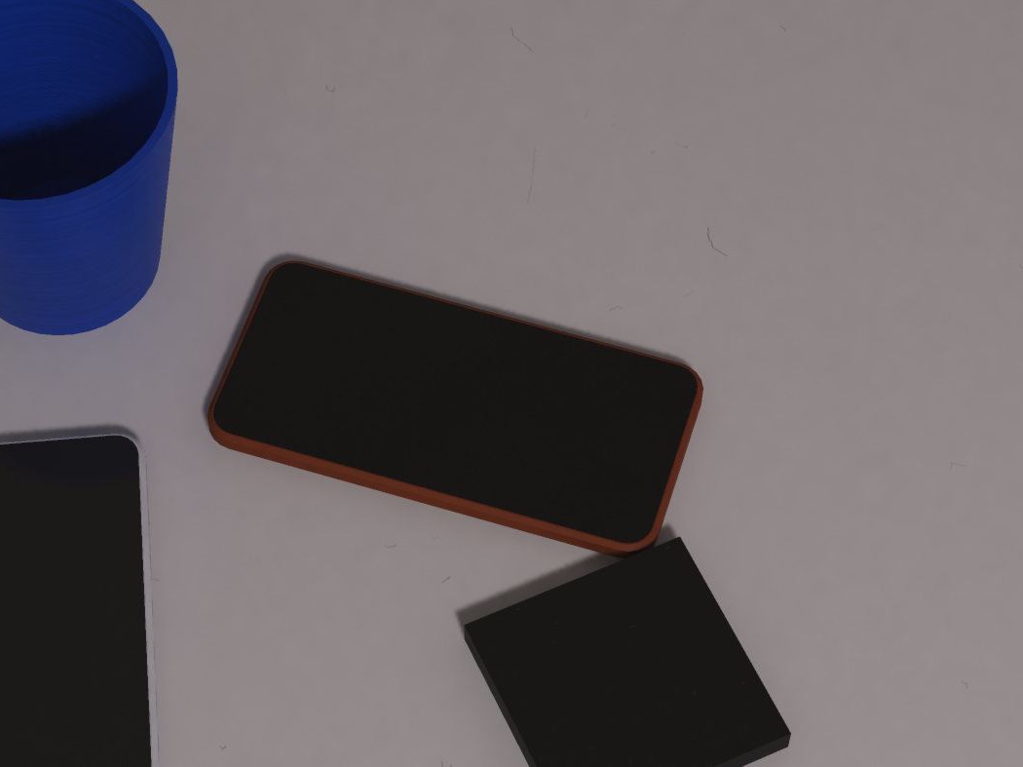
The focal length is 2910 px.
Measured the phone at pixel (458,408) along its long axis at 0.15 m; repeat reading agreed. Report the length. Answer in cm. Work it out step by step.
Real span = 15.0 cm (as stated)
So the length is 15.0 cm.
